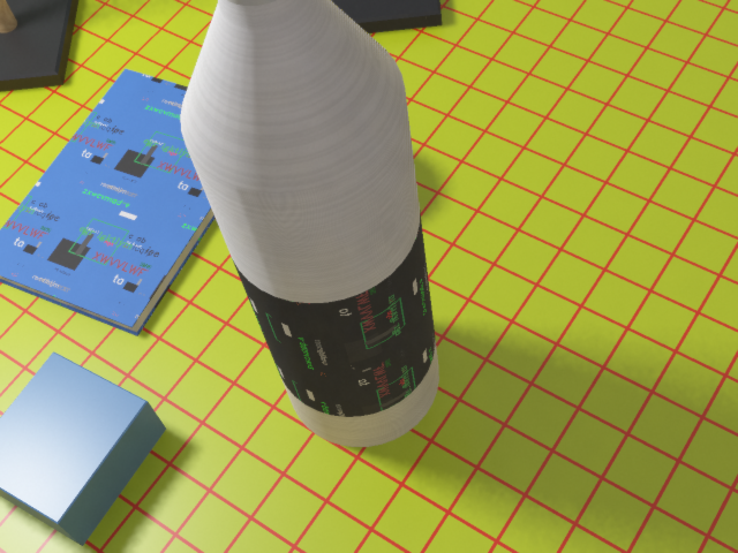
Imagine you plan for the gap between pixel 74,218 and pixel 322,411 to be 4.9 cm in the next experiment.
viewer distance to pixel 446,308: 60.2 cm.
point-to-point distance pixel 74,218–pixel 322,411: 23.8 cm.
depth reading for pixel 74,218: 65.7 cm.
